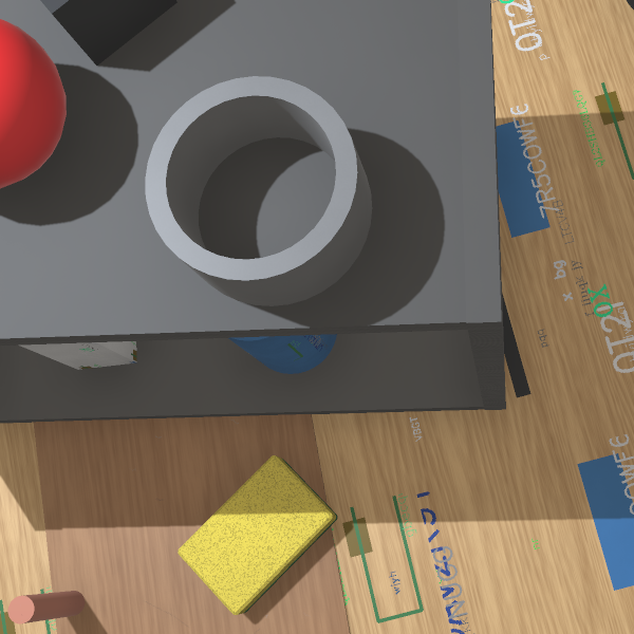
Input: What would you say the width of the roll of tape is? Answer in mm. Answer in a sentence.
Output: I'd estimate 104 mm.
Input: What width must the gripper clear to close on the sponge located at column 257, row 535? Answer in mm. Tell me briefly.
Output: Looks like 66 mm.
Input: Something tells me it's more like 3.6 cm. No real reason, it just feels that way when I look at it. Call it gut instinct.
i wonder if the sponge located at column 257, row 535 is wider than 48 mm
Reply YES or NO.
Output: YES.
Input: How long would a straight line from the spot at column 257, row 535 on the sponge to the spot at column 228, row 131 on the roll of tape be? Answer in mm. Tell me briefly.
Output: Just about 356 mm.
